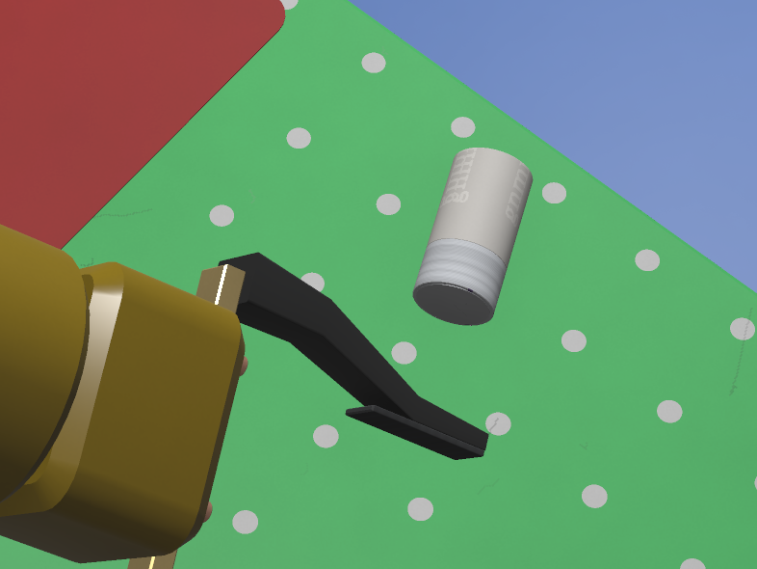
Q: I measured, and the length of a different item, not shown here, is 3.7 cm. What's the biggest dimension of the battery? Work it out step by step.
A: Distance from the camera: about 97.7 cm
Edges: (447, 321), (497, 150)
Apparent span = sqrt((497 - 447)^2 + (321 - 150)^2) = 178 px
Focal length: about 3140 px
Real span = distance from the camera * apparent span / focal length = 97.7 * 178 / 3140 = 5.5 cm
